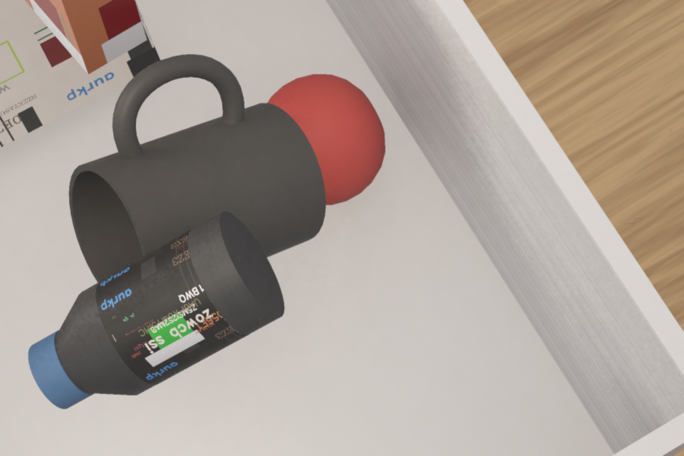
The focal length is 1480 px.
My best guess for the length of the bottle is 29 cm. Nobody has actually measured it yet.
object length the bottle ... 10.5 cm
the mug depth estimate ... 62.6 cm
